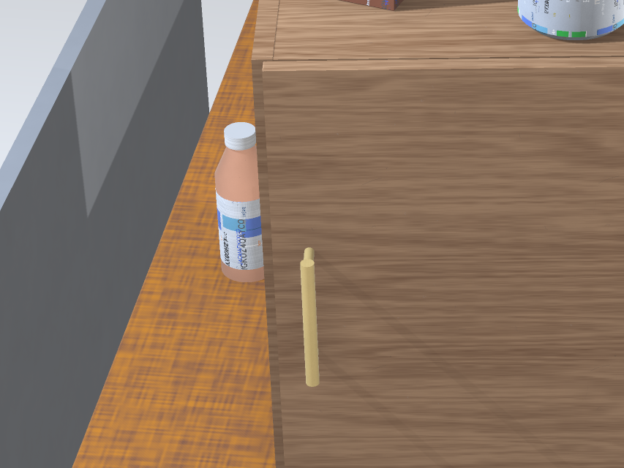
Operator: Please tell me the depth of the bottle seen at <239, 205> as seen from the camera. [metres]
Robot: 2.09
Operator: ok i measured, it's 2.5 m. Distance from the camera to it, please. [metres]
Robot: 2.5
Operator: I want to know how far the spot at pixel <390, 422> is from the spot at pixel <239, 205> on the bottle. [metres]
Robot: 0.43
